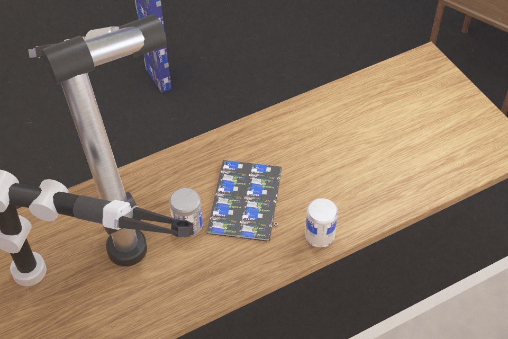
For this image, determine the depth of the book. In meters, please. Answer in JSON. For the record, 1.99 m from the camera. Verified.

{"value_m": 1.99}

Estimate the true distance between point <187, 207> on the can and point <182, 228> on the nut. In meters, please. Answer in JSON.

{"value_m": 0.32}

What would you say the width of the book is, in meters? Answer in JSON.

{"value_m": 0.16}

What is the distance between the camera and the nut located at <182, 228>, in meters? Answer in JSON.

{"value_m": 1.53}

